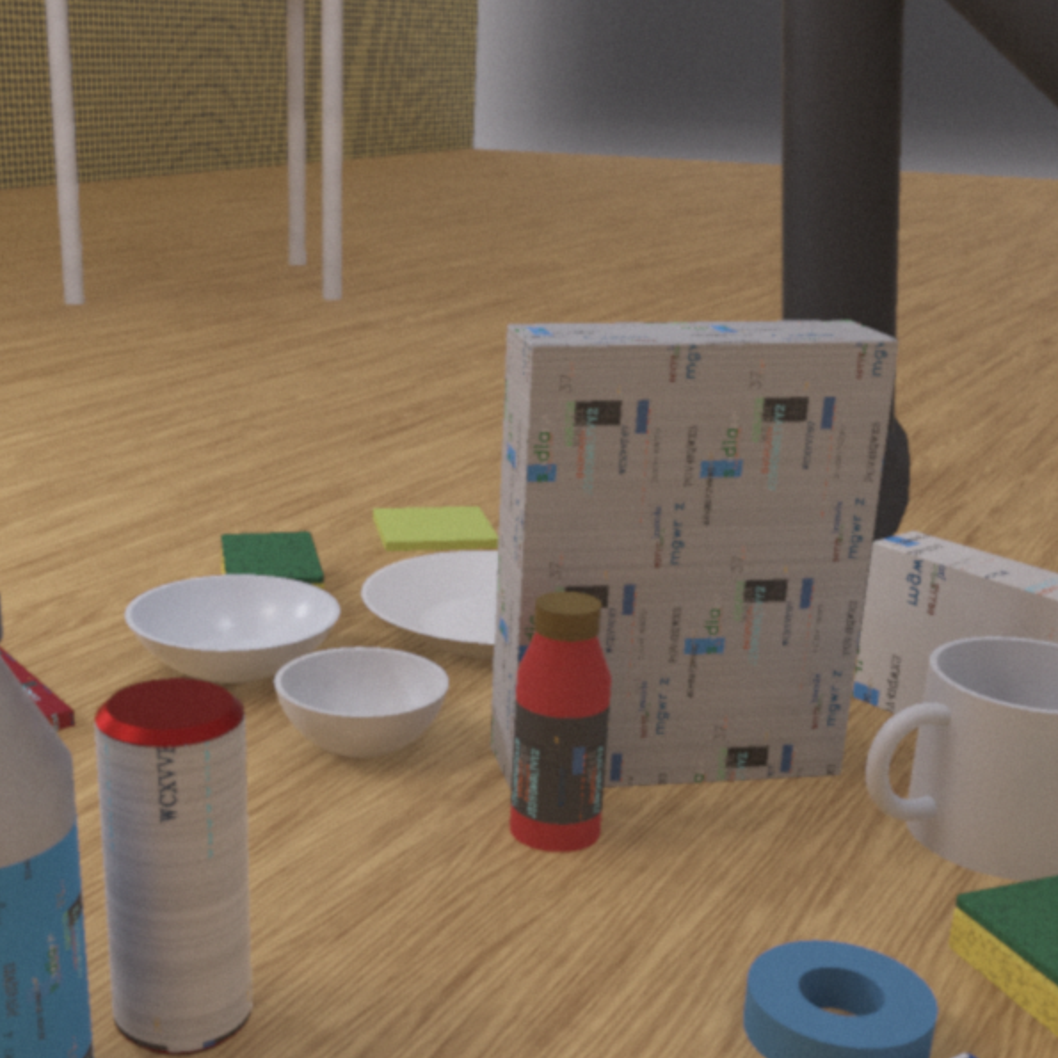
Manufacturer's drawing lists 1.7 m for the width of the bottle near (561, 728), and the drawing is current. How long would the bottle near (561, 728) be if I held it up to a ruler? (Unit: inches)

Somewhere around 4.8 inches.

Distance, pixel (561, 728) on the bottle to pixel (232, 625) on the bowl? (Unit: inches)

About 12.8 inches, straight-line.

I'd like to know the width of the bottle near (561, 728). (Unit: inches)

About 1.7 inches, going by the photo. Is 1.7 m a typo?

